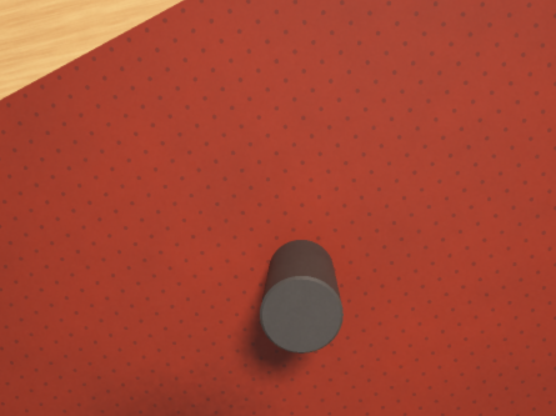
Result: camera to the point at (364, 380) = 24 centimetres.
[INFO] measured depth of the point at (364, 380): 24 centimetres
